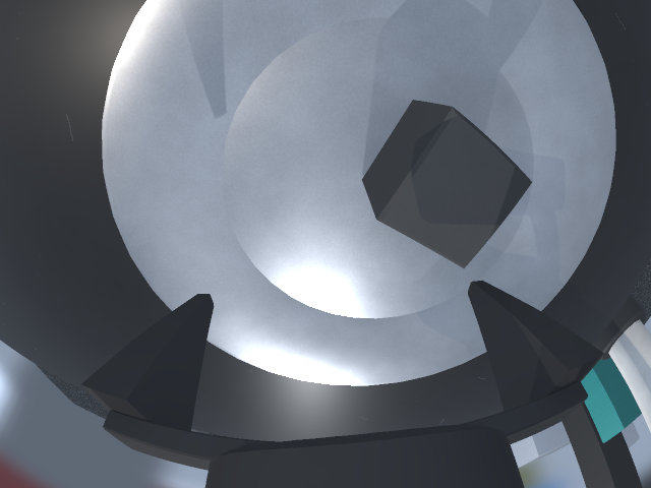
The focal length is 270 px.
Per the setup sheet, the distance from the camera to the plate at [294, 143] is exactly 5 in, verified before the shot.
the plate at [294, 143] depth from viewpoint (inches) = 5
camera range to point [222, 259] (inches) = 6
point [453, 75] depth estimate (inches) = 4
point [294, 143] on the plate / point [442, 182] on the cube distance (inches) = 3
